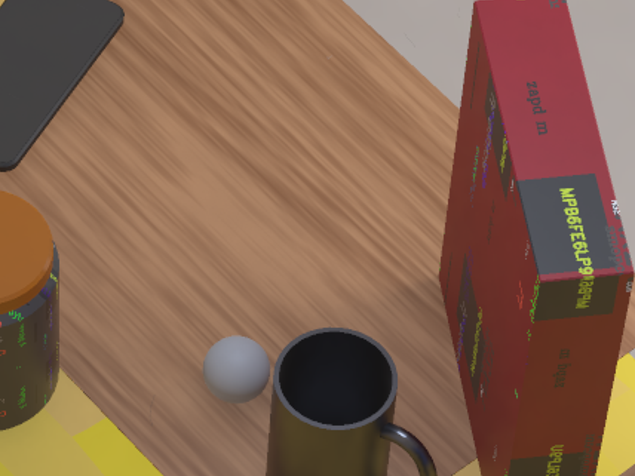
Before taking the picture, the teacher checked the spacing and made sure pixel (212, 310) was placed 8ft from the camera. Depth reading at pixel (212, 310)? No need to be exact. Based on your figure, 8ft.
